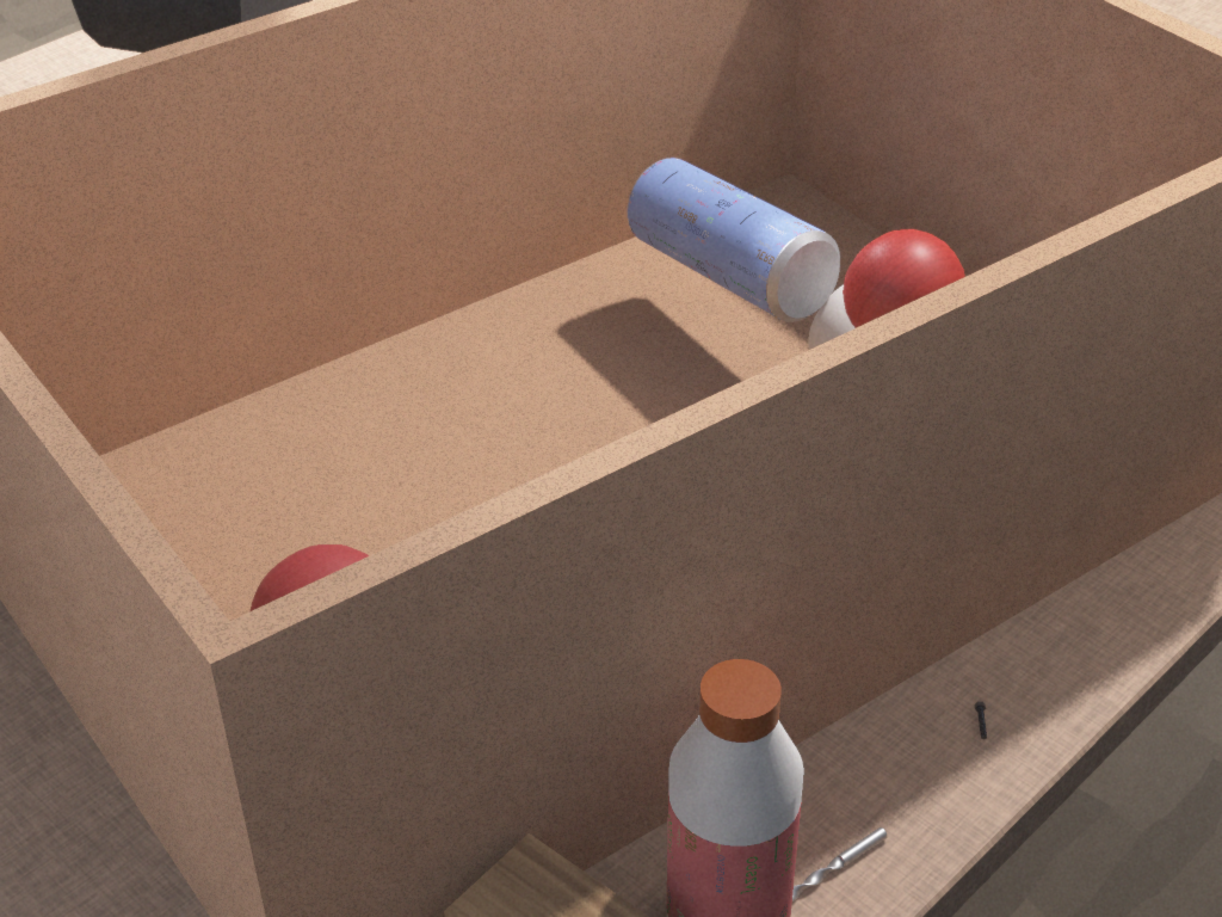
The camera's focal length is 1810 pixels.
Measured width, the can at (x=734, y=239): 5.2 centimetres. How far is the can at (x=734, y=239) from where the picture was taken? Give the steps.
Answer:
Physical span = 5.2 cm (from the question)
Edge pixels: (710, 279), (756, 197)
Span in the image = √((756 − 710)² + (279 − 197)²) = 94 px
Distance = focal length × physical span ÷ span in the image = 1810 × 5.2 ÷ 94 = 100.1 cm
